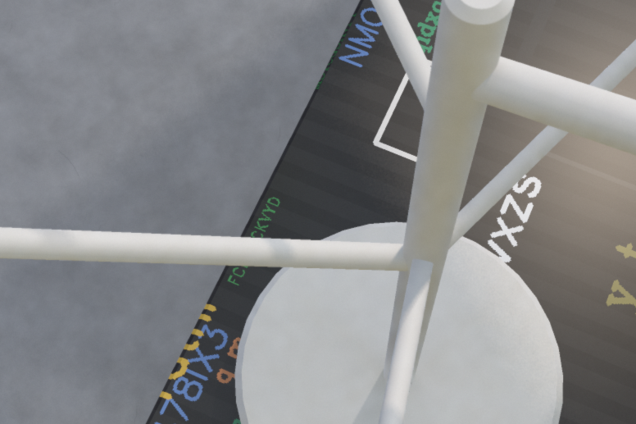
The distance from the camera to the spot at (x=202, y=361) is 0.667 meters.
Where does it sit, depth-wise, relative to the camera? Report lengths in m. 0.667
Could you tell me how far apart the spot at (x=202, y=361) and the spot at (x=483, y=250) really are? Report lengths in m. 0.178
